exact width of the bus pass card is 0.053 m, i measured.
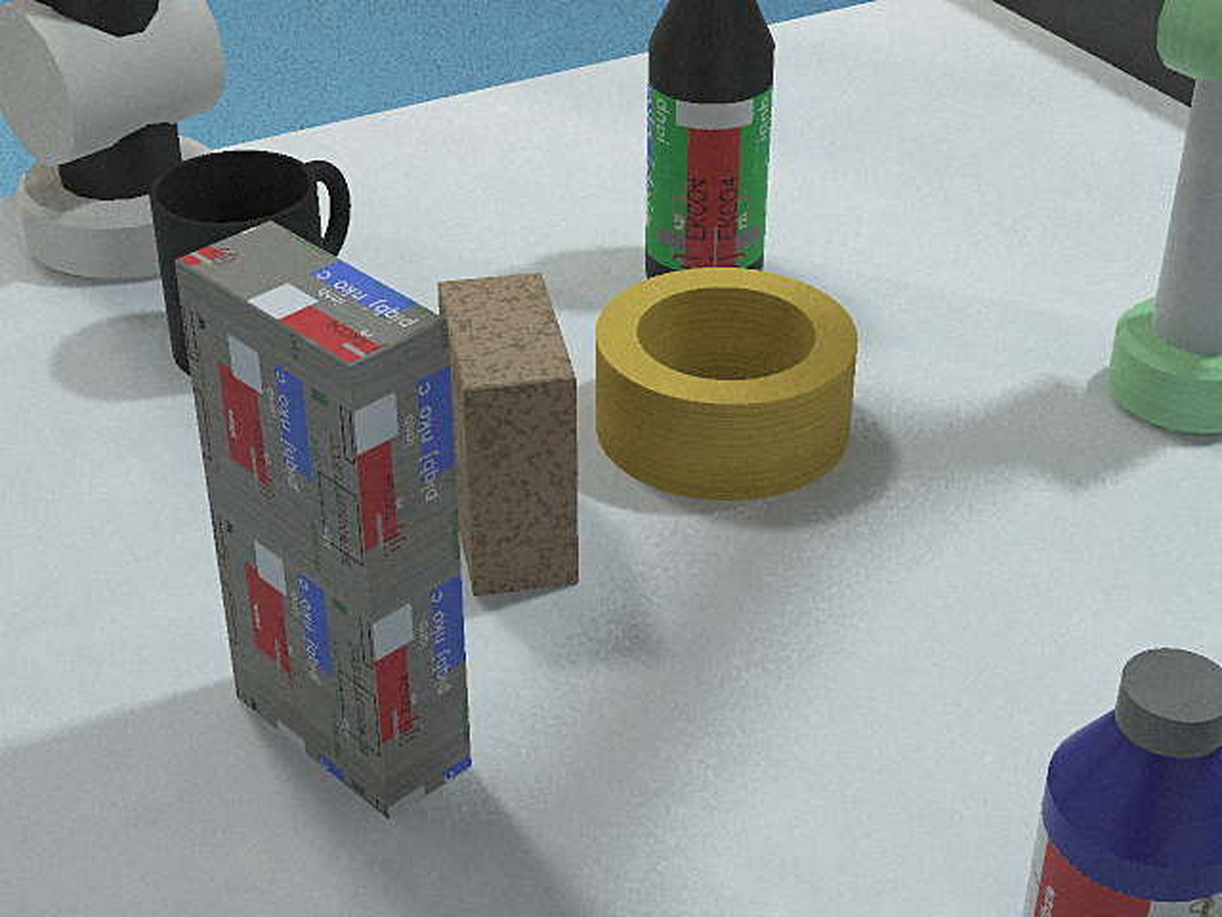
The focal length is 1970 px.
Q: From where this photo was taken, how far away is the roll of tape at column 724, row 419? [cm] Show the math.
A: Actual span ≈ 10.7 cm
Opposite edges: (596, 383), (852, 383)
Span in the image = 852 - 596 = 256 px
Distance = focal length · actual span / span in the image = 1970 · 10.7 / 256 = 82.3 cm
